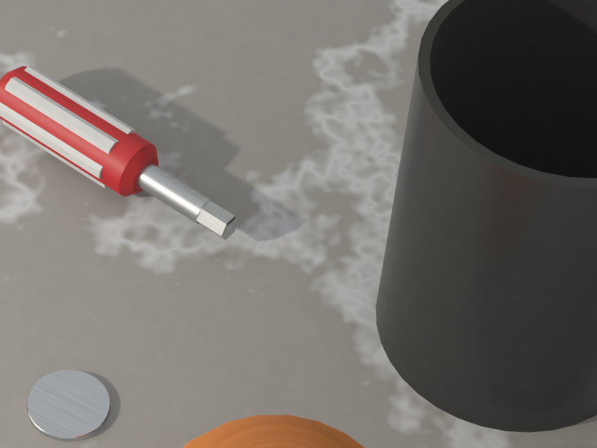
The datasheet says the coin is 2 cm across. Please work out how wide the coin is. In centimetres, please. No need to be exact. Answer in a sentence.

The width across the coin works out to 2 cm.

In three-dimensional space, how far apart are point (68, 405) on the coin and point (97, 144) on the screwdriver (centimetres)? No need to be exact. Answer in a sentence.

Point (68, 405) on the coin and point (97, 144) on the screwdriver are 7 cm apart.

